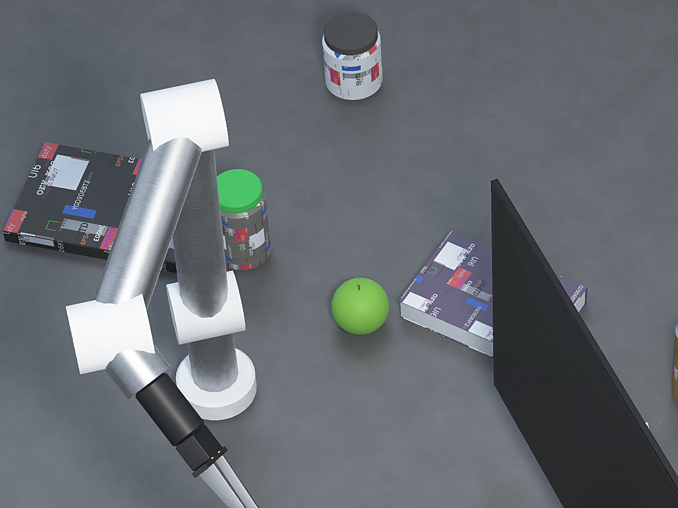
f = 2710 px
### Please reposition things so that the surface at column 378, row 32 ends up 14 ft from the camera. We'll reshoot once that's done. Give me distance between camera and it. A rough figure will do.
12 ft

